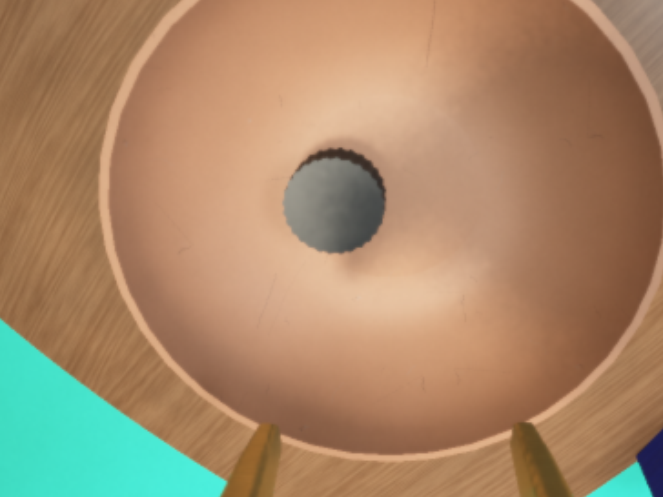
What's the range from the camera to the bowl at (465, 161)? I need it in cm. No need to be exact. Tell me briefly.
17 centimeters.
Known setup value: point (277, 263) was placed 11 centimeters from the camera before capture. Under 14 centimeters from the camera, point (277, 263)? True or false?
True
